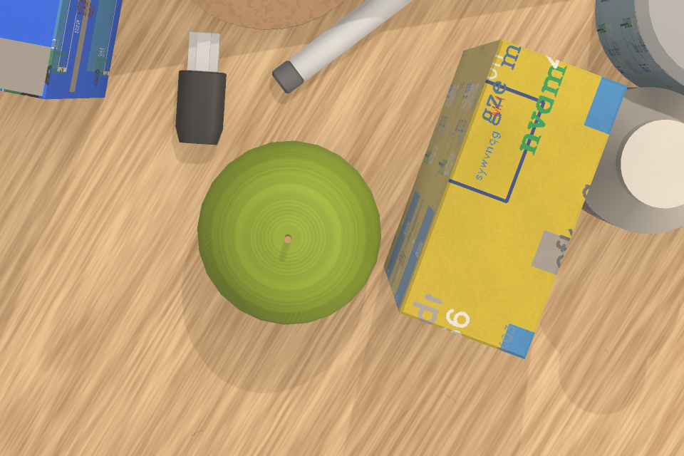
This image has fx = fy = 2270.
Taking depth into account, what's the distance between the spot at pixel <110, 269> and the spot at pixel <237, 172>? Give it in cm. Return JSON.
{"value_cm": 8.1}
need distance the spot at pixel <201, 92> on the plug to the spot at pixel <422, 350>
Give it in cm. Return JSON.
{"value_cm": 13.3}
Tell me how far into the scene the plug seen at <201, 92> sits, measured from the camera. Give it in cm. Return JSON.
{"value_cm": 86.8}
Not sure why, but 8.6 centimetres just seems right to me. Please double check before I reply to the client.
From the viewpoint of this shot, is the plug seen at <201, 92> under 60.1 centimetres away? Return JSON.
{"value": false}
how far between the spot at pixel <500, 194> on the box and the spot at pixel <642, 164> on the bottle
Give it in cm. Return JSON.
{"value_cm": 8.9}
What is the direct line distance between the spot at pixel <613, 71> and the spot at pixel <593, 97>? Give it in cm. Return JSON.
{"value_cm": 19.4}
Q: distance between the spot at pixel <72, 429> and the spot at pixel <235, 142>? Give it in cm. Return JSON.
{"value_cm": 13}
